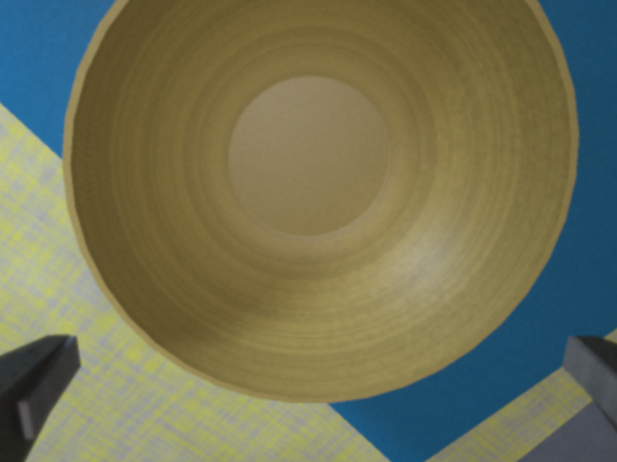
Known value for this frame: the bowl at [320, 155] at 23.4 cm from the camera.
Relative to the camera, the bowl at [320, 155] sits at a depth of 23.4 cm.
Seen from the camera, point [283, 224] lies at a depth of 24.3 cm.
